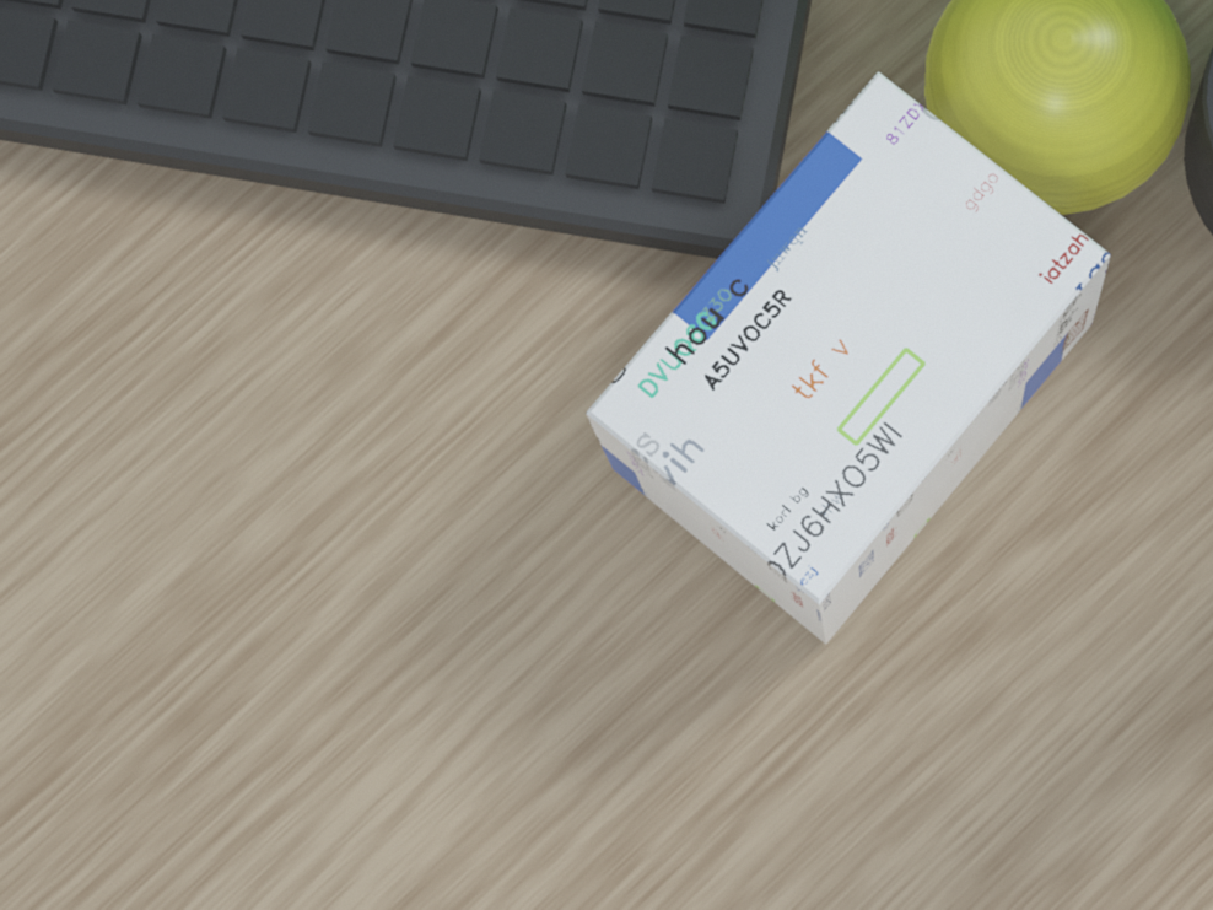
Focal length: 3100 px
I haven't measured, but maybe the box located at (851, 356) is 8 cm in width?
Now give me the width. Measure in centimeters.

9.9 centimetres

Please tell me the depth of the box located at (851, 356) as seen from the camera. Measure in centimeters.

61.6 centimetres

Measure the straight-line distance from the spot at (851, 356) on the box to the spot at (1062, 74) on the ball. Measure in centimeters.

7.4 centimetres

